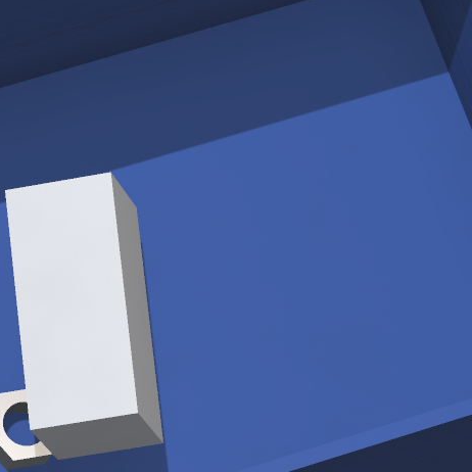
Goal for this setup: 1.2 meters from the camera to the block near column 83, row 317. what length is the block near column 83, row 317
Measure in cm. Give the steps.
Depth ≈ 214.0 cm
Edge pixels: (67, 180), (98, 453)
Apparent span = √((98 − 67)² + (453 − 180)²) = 275 px
Focal length ≈ 4740 px
Real span = depth × apparent span ÷ focal length = 214.0 × 275 ÷ 4740 = 12.4 cm
